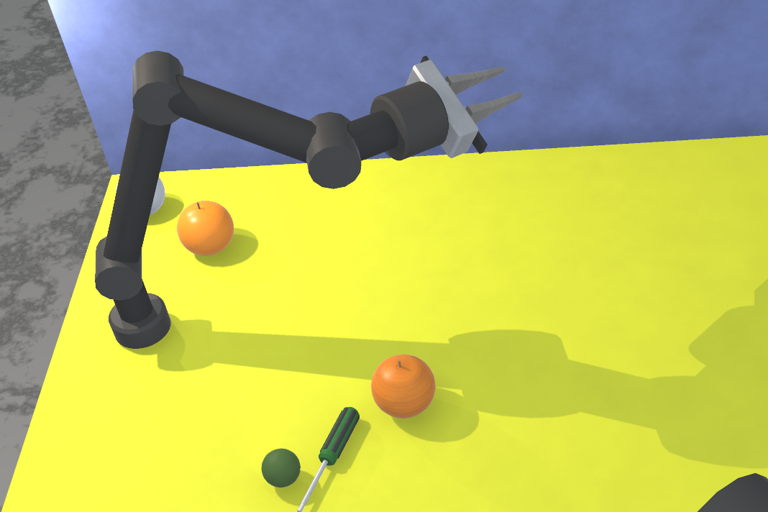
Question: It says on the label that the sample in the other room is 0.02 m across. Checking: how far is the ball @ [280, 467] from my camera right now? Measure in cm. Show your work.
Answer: Actual size ≈ 4.1 cm
Endpoints: (262, 468), (300, 468)
Size in the image = 300 - 262 = 38 px
Focal length ≈ 1190 px
Distance from the camera = focal length × actual size / size in the image = 1190 × 4.1 / 38 = 128.4 cm
